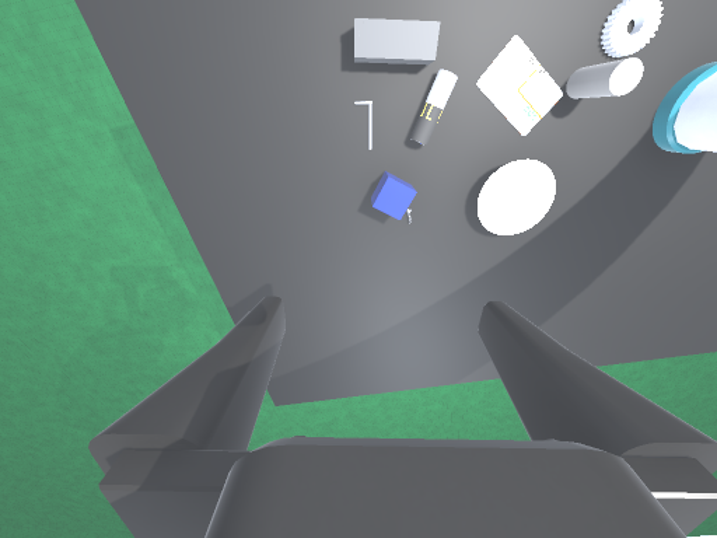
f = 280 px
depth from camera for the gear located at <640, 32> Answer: 278 millimeters
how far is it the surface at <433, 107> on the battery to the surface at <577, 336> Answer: 461 millimeters
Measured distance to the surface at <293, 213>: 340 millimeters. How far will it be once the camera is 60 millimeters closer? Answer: 280 millimeters
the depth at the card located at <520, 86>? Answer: 279 millimeters
